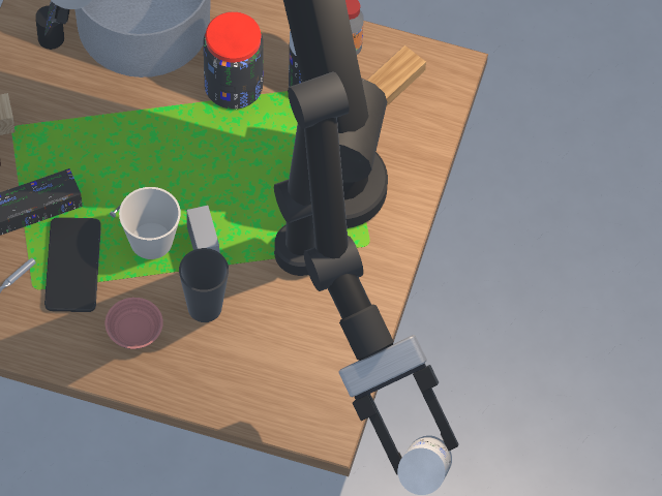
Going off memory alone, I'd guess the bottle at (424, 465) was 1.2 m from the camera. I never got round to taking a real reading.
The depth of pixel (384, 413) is 4.8 m.
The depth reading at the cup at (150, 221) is 4.3 m.
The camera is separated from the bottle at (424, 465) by 3.9 m.
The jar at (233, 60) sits 4.3 m from the camera.
